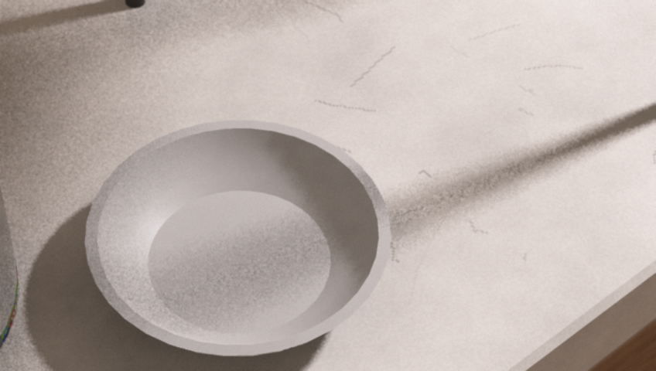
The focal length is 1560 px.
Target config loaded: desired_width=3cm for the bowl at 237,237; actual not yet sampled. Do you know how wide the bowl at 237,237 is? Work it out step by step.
Distance ≈ 38.2 cm
Edges: (85, 238), (391, 238)
Apparent size = 391 - 85 = 306 px
Real size = distance * apparent size / focal length = 38.2 * 306 / 1560 = 7.5 cm
